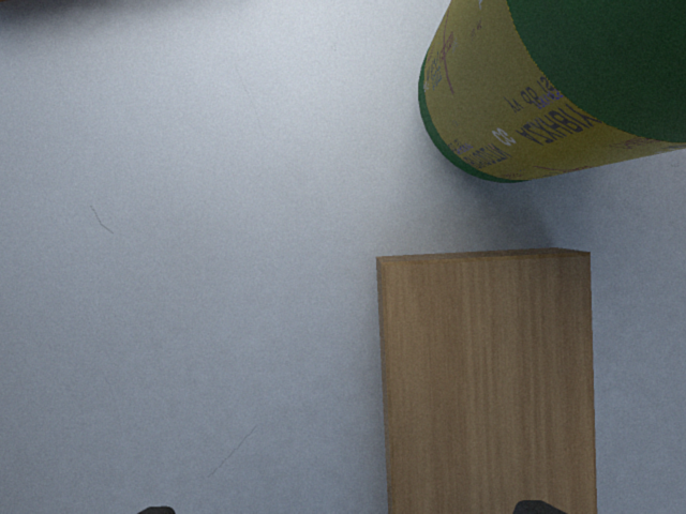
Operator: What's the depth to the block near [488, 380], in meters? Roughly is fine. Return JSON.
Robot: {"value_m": 0.16}
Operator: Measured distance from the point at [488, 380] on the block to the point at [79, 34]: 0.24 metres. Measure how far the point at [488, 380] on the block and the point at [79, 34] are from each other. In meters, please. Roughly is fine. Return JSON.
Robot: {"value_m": 0.24}
